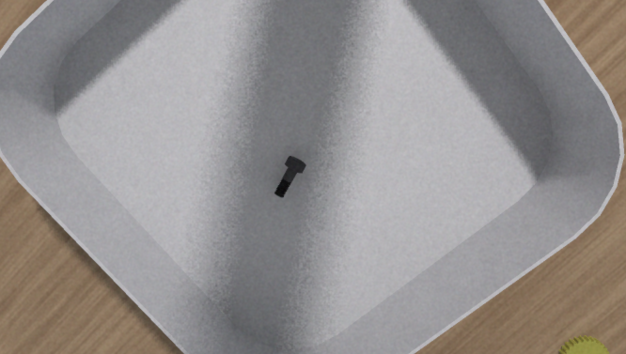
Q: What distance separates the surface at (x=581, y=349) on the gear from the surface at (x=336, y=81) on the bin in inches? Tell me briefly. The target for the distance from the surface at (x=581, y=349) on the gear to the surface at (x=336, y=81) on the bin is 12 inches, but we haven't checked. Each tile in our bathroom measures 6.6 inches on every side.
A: Around 11.2 inches.
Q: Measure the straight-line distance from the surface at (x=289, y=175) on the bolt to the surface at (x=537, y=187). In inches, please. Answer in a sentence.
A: The distance is about 7.1 inches.
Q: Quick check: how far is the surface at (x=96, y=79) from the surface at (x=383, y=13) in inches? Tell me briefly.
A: About 8.1 inches, straight-line.
